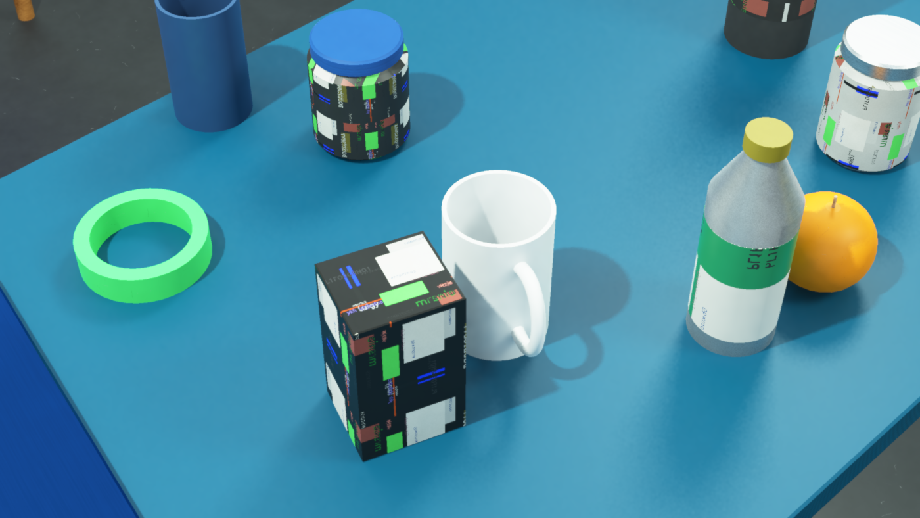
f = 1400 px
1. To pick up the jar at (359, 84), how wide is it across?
roughly 0.08 m
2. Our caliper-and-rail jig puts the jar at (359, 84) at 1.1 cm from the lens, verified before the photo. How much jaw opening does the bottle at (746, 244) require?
Close to 0.06 m.
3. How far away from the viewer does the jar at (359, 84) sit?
That 1.1 cm doesn't fit this picture. I'd estimate 1.08 m.
